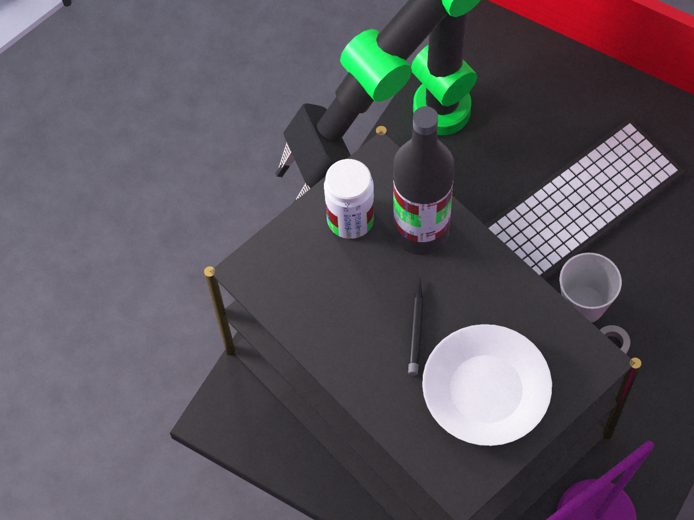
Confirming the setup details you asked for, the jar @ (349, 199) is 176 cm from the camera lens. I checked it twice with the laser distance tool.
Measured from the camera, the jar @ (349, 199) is 176 cm away.
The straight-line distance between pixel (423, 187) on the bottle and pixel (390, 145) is 23 cm.
